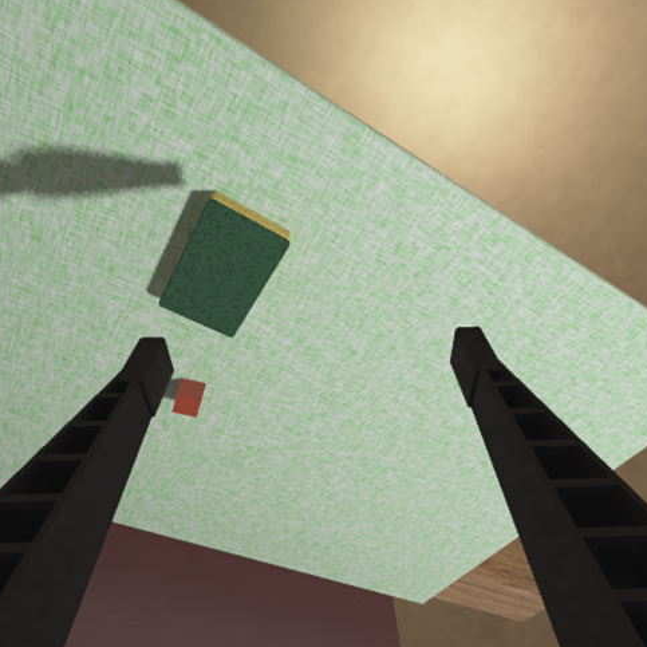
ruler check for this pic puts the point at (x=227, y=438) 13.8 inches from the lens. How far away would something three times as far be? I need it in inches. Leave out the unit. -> 41.4
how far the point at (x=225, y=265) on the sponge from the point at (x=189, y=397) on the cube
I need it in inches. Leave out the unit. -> 4.3
